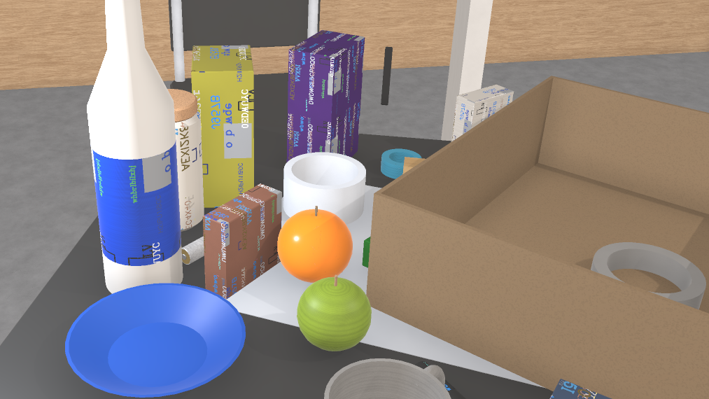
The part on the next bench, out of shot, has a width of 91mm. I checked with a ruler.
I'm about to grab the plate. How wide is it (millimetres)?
150
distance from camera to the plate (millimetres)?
693
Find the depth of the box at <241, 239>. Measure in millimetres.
743
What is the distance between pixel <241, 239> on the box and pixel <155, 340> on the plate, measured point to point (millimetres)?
123
